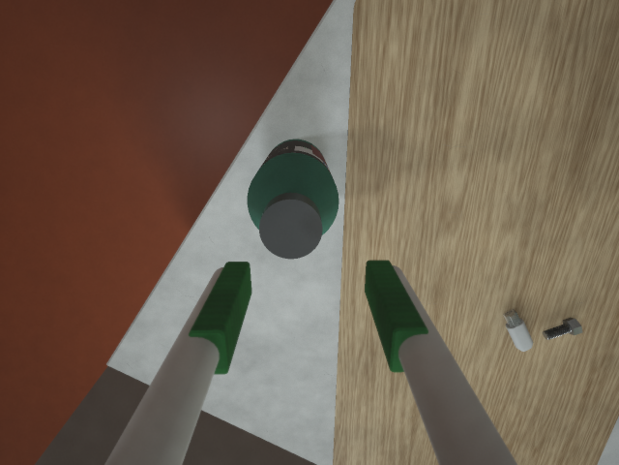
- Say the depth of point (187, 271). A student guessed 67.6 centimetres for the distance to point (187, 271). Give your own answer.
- 33.8 centimetres
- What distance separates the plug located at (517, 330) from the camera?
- 35.7 centimetres
